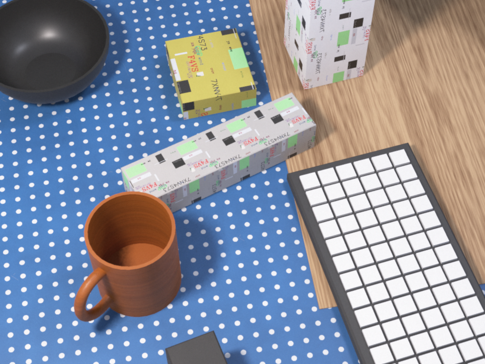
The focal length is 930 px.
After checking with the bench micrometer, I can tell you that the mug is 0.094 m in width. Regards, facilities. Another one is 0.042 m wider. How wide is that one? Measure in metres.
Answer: 0.136 m.
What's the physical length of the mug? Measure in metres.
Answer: Roughly 0.144 m.
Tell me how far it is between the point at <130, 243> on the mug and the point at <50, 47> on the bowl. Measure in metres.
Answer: Roughly 0.338 m.
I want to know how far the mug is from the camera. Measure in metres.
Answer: Roughly 1.106 m.
